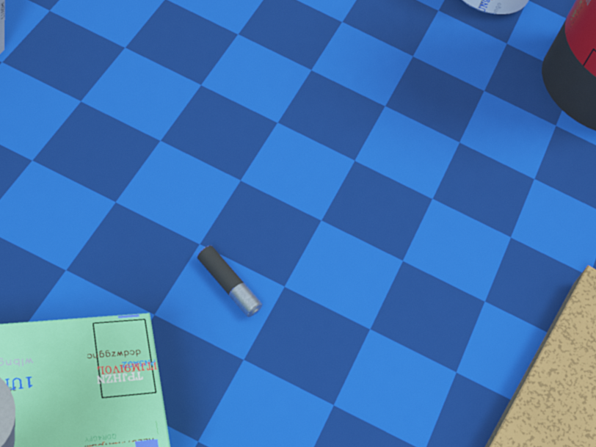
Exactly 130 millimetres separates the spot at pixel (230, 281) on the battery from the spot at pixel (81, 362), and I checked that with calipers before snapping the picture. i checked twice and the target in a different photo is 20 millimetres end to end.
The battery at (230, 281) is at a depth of 607 millimetres.
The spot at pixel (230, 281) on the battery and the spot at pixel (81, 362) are 130 millimetres apart.
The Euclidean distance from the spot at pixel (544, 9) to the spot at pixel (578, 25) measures 96 millimetres.
